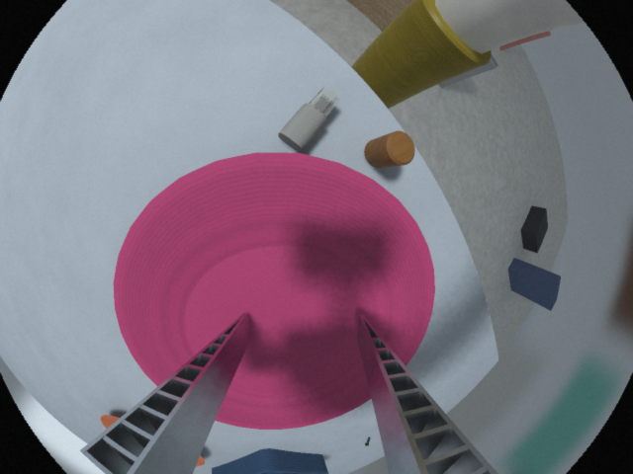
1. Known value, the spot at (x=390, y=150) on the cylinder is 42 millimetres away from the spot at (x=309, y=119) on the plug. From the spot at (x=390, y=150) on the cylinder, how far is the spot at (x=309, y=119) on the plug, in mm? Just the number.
42
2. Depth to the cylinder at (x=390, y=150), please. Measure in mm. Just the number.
93
